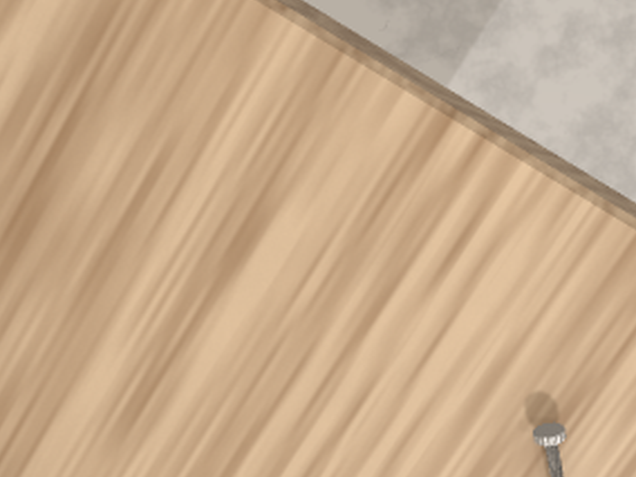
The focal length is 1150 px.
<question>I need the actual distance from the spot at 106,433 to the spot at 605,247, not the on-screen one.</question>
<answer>11.9 cm.</answer>
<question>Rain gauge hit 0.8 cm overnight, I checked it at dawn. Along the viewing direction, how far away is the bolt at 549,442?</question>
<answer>25.2 cm.</answer>
